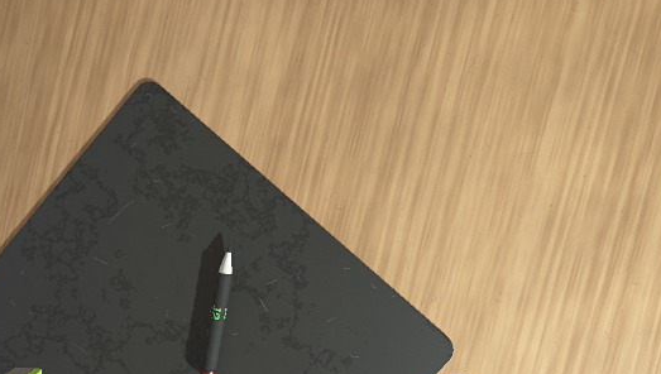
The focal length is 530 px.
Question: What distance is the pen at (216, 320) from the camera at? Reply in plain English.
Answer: Seen from the camera, the pen at (216, 320) lies at a depth of 36.7 centimeters.

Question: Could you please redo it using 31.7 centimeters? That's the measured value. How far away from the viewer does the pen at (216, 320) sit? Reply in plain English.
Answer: The depth of the pen at (216, 320) is 31.7 centimeters.

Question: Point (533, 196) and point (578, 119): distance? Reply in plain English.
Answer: The straight-line distance between point (533, 196) and point (578, 119) is 5.1 centimeters.

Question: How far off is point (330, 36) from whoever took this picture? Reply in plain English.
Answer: The camera is separated from point (330, 36) by 31.8 centimeters.

